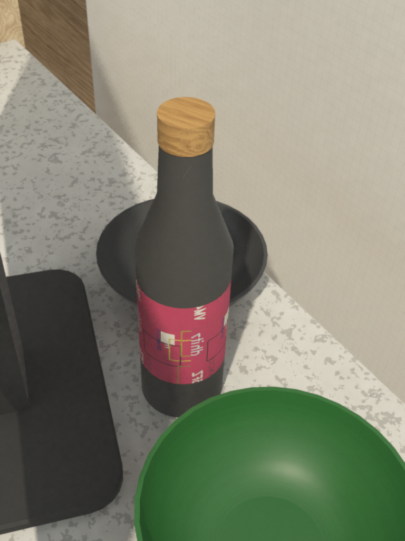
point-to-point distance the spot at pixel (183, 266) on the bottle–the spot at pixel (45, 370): 17.2 cm
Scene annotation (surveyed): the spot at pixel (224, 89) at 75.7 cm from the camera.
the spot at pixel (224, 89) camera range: 75.7 cm
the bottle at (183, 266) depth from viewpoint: 40.3 cm
